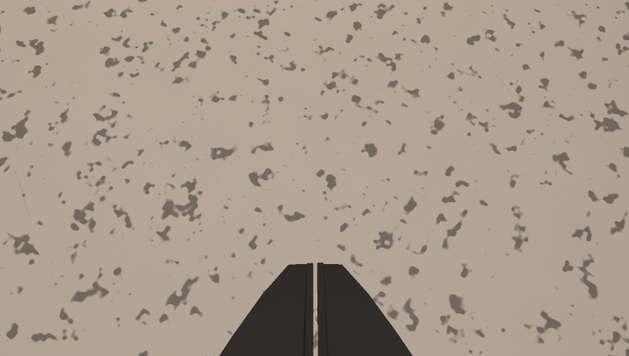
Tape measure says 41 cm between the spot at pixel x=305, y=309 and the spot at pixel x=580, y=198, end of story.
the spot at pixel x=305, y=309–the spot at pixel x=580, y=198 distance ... 41 cm
